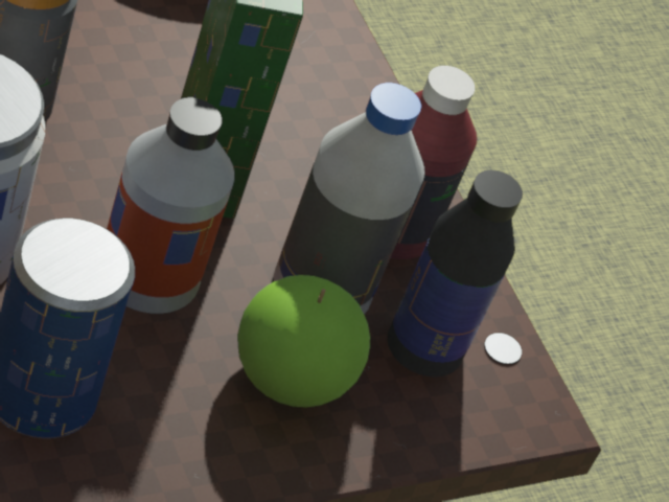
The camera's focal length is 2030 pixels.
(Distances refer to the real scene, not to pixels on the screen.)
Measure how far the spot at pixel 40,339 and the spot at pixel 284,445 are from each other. 18.2 centimetres or so.
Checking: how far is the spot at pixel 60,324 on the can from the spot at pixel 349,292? About 23.4 centimetres apart.
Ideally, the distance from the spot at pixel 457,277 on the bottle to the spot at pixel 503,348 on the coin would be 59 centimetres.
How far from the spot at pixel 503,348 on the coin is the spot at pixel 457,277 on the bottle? Somewhere around 11.2 centimetres.
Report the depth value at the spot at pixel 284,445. I'd estimate 120.6 centimetres.
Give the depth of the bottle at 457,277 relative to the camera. Depth: 120.8 centimetres.
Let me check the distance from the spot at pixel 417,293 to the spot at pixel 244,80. ~16.7 centimetres
